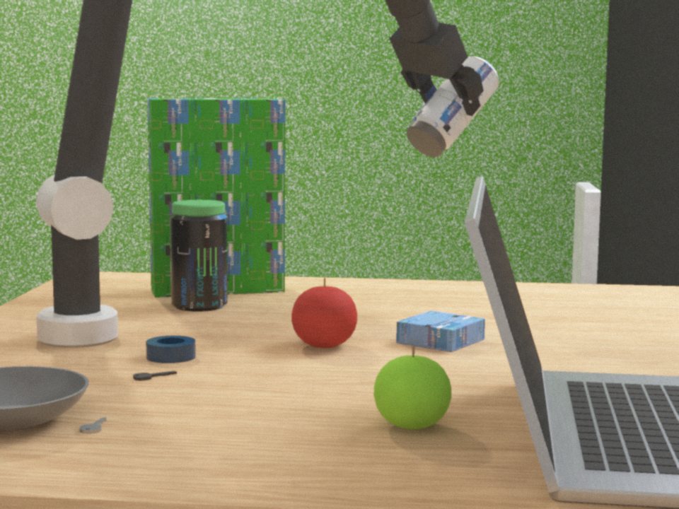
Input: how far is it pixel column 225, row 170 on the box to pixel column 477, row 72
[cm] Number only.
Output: 38.2
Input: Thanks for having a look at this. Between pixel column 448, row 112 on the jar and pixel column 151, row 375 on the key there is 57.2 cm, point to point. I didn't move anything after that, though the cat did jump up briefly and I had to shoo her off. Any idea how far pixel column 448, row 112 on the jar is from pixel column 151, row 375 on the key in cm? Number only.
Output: 57.2
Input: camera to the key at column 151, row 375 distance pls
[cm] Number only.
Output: 119.7
